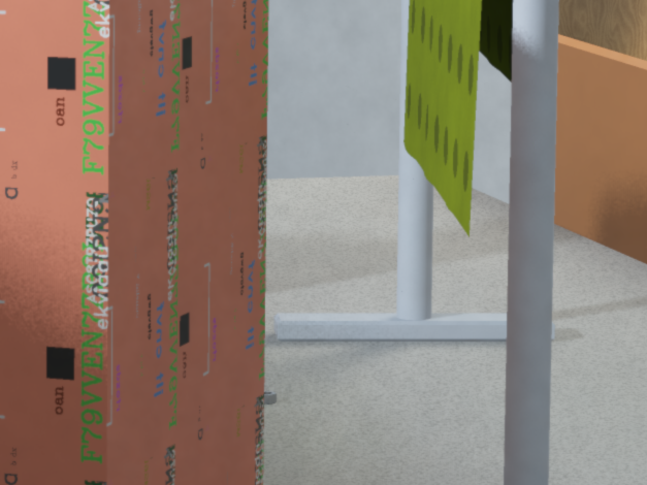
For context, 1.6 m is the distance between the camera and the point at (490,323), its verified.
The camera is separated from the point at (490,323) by 1.6 m.
